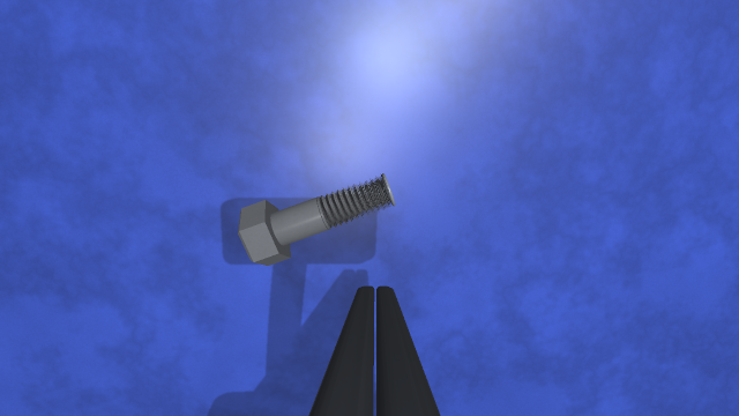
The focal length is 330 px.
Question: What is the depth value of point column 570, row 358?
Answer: Roughly 18.5 cm

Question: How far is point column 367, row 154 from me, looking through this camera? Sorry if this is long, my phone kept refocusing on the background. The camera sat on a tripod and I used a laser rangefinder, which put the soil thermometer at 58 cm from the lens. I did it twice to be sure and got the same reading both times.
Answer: Roughly 15.5 cm

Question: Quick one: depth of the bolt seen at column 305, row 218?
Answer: Roughly 14 cm

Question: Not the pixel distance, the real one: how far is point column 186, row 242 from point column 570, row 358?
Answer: Roughly 21.4 cm

